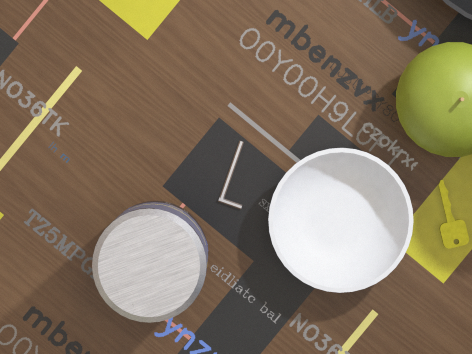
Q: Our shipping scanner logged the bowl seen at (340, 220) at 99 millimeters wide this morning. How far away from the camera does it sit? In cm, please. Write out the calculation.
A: True size = 9.9 cm (as stated)
Edges: (271, 237), (410, 202)
Apparent size = √((410 - 271)² + (237 - 202)²) = 143 px
Focal length ≈ 1810 px
Depth = focal length · true size / apparent size = 1810 · 9.9 / 143 = 125.3 cm
